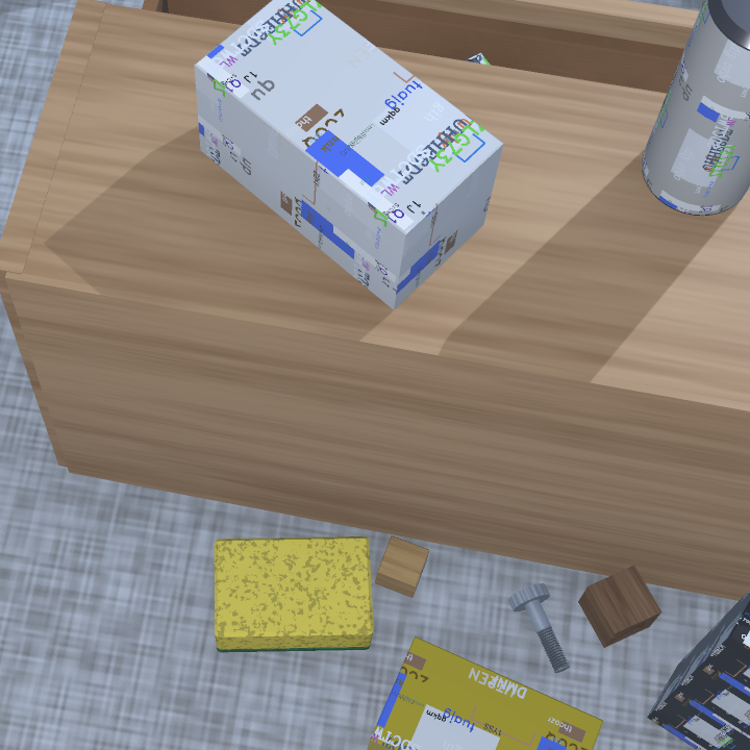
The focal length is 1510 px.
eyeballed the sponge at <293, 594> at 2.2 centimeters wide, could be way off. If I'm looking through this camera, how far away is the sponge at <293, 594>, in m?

About 0.885m.

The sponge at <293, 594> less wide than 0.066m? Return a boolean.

False

